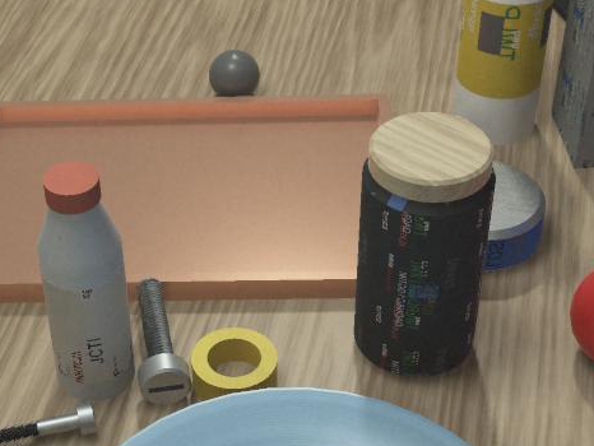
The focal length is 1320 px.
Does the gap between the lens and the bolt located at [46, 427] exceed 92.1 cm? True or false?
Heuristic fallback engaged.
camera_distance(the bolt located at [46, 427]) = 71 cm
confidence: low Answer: False.
